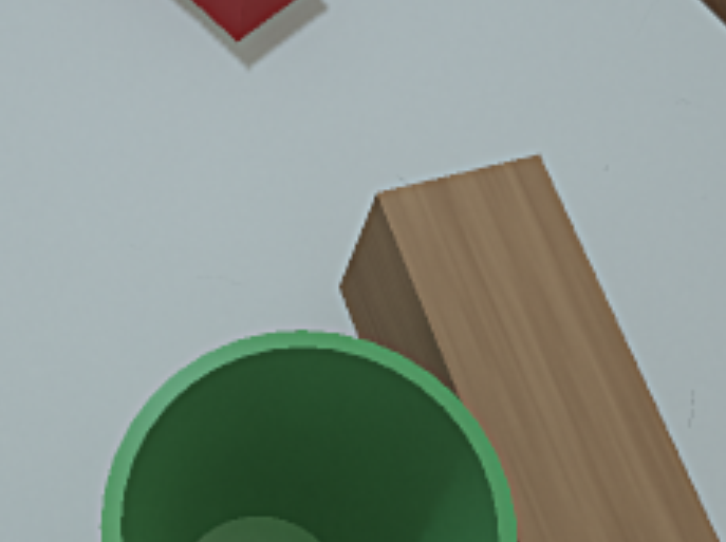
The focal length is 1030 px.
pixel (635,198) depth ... 30.2 centimetres
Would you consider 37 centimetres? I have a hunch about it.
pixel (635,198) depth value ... 30.2 centimetres
